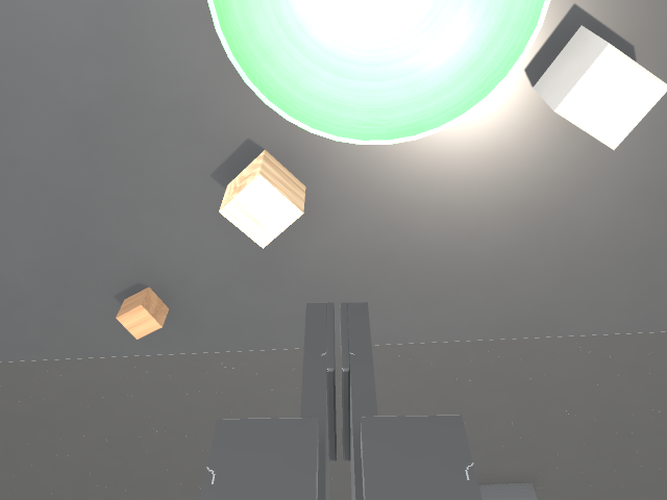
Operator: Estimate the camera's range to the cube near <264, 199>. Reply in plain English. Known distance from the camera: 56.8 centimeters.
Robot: The range from the camera to the cube near <264, 199> is 56.8 centimeters.
